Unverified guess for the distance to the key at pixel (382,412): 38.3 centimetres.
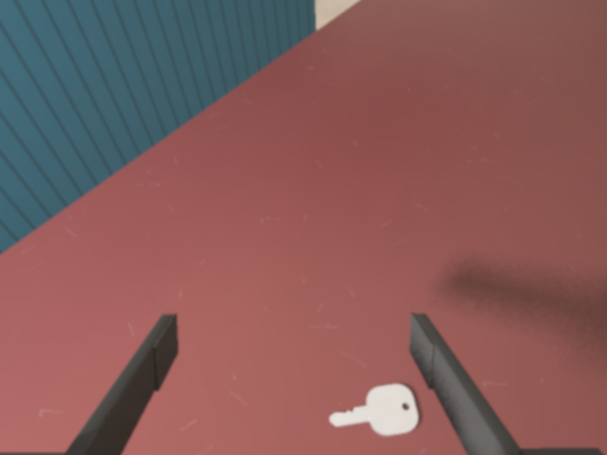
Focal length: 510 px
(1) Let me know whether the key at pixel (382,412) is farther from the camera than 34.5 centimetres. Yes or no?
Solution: no
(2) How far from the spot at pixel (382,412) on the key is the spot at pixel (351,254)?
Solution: 9.7 centimetres
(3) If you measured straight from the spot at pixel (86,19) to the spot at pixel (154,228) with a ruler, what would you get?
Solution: 35.8 centimetres
